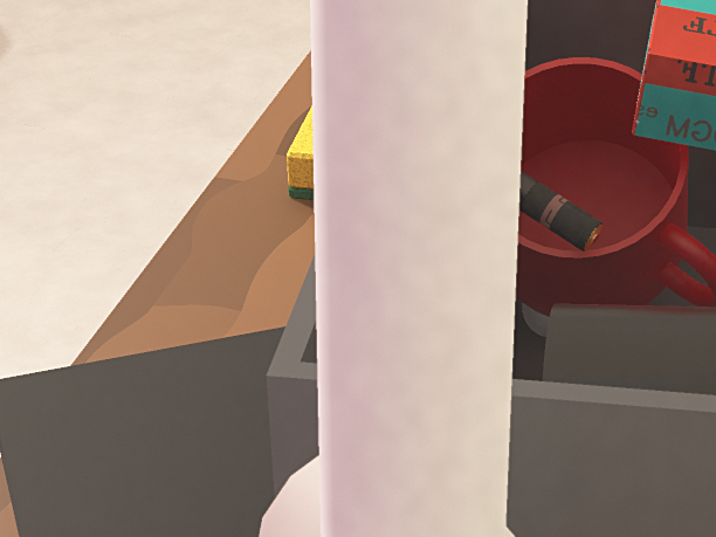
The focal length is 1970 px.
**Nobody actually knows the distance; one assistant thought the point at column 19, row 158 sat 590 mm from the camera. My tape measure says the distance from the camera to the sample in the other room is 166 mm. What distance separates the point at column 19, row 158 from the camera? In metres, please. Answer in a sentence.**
The distance from the camera to the point at column 19, row 158 is 2.72 m.

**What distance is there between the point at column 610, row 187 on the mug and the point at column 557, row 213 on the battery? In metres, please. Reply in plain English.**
Straight-line distance, the point at column 610, row 187 on the mug to the point at column 557, row 213 on the battery: 0.105 m.

